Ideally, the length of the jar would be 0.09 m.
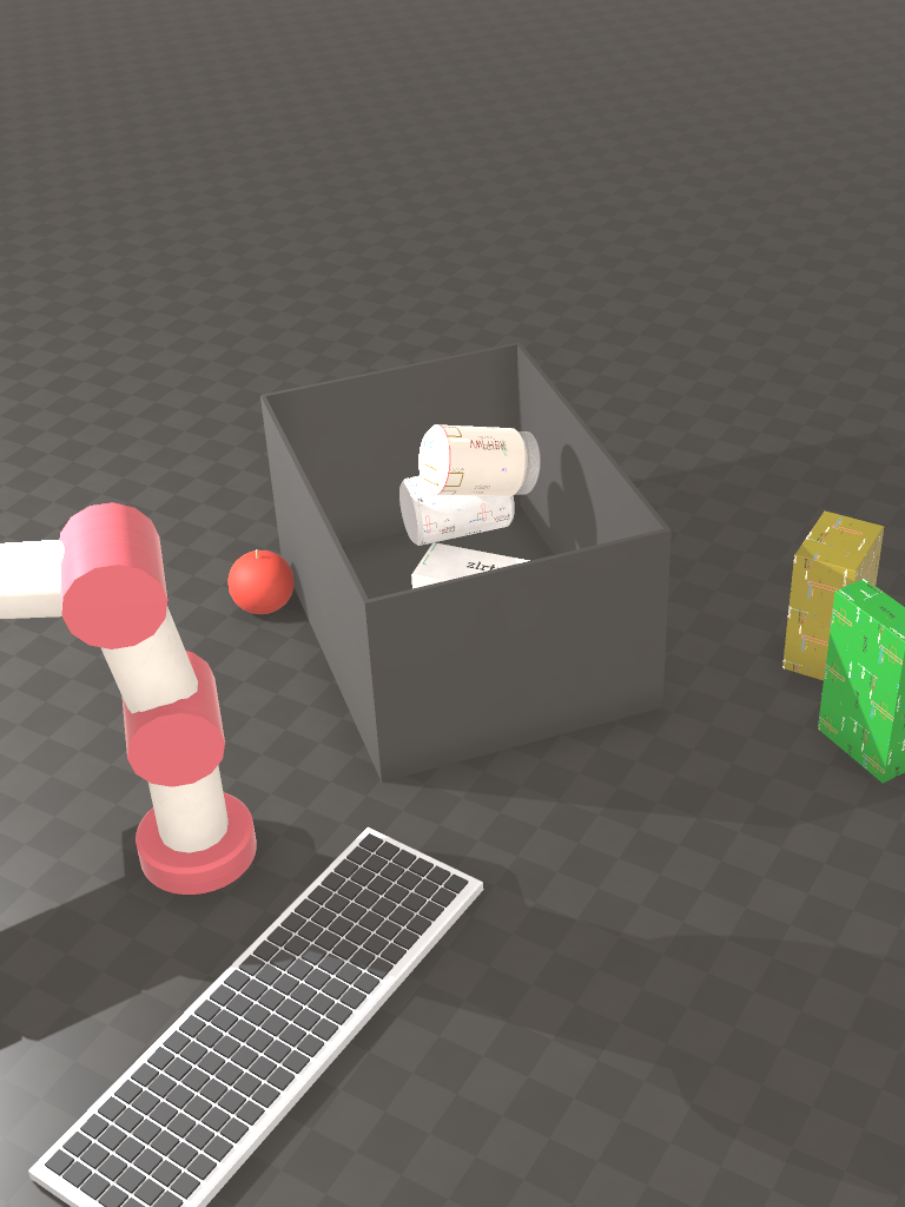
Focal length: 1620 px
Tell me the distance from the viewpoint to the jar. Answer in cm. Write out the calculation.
Physical size ≈ 12.6 cm
Edge pixels: (418, 459), (540, 463)
Size in pixels = sqrt((540 - 418)^2 + (463 - 459)^2) = 122 px
Depth = focal length * physical size / size in pixels = 1620 * 12.6 / 122 = 167.3 cm
